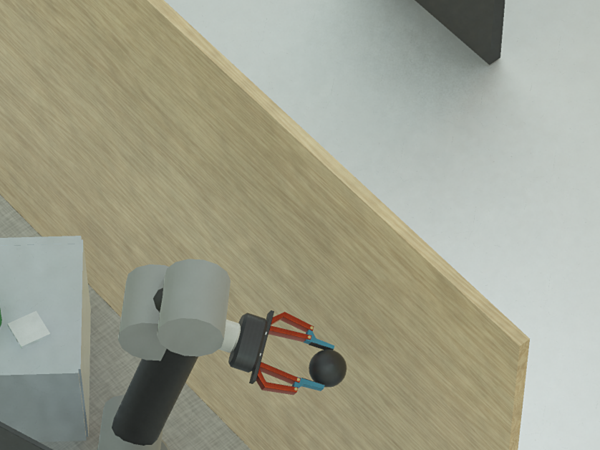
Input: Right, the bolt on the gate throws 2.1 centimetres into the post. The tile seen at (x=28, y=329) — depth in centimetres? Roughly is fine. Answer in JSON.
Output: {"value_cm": 439}
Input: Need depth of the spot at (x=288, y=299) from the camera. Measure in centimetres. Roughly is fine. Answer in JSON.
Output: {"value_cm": 457}
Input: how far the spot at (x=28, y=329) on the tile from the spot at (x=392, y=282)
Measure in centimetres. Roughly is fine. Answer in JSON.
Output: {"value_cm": 59}
